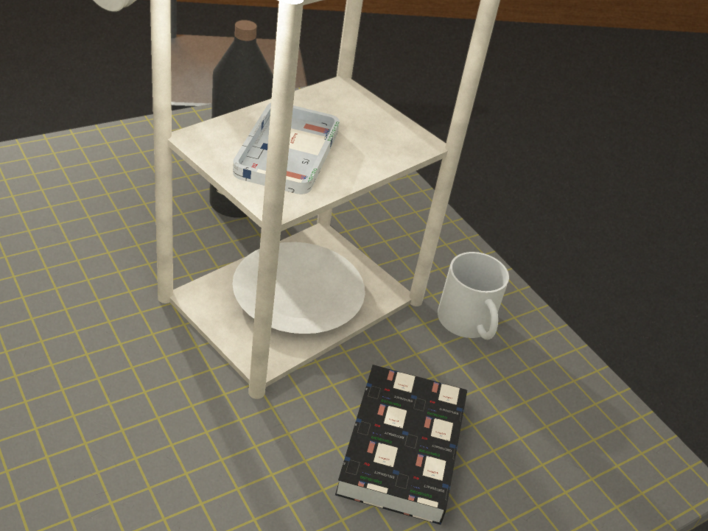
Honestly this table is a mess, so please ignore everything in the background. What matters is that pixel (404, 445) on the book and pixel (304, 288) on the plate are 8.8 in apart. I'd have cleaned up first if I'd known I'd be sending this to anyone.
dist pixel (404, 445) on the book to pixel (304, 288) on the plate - 8.8 in
